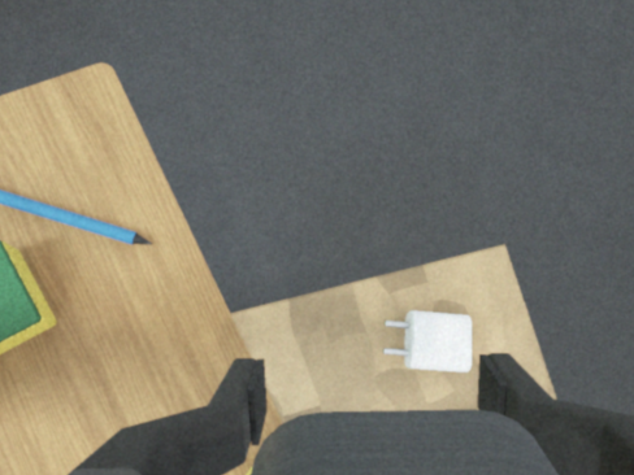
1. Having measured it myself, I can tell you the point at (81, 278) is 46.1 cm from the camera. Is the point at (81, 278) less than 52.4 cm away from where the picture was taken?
yes
